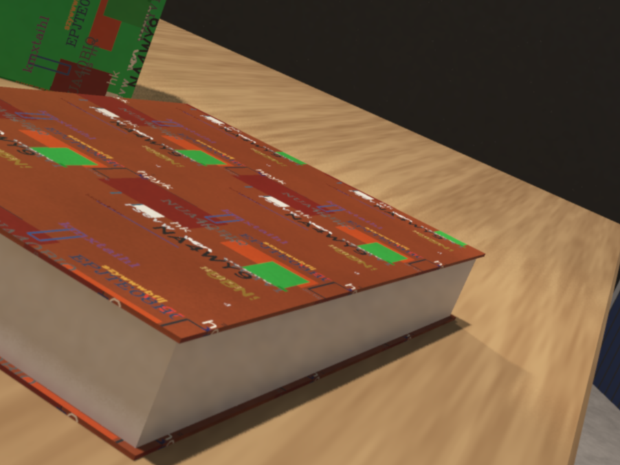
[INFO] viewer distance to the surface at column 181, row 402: 184 mm.
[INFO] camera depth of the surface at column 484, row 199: 585 mm.
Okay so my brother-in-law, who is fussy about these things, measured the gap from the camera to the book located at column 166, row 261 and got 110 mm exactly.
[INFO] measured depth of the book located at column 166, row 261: 110 mm.
